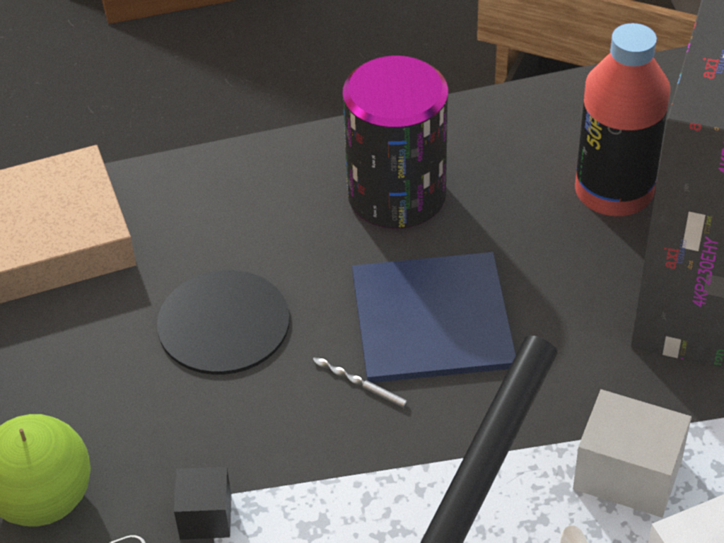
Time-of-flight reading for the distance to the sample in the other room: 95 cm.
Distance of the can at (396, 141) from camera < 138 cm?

yep

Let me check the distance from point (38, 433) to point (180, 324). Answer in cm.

16.4 cm

